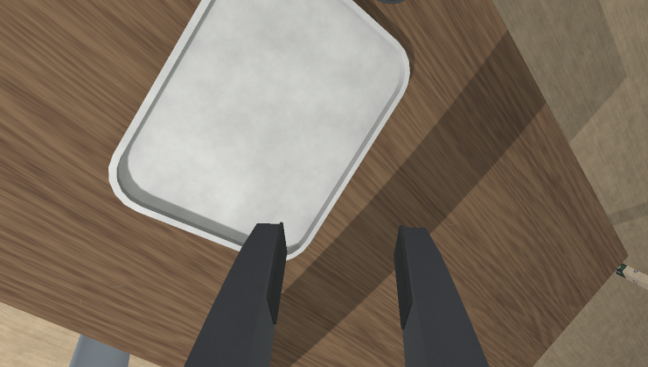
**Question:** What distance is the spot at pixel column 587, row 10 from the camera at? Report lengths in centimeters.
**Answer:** 134.1

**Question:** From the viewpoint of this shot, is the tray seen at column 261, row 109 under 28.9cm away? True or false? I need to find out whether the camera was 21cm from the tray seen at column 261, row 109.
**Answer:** false

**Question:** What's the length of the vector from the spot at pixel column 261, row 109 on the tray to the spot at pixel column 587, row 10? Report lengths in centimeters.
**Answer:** 154.9

